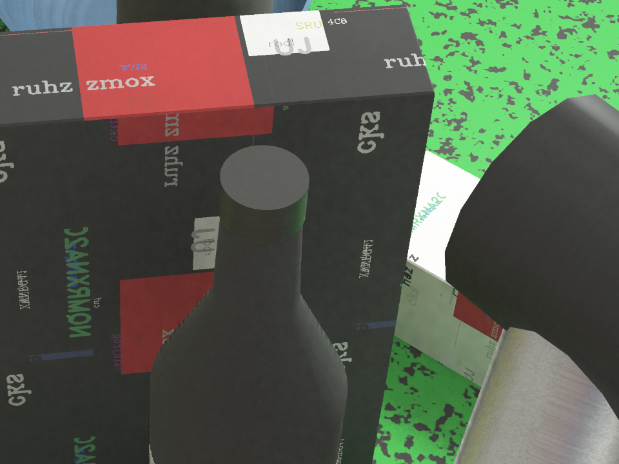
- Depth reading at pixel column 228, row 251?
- 24.2 inches
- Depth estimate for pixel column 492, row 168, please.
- 19.5 inches
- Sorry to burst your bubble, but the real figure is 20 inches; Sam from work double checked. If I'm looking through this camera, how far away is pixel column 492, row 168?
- 20 inches
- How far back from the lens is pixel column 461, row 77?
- 43.6 inches
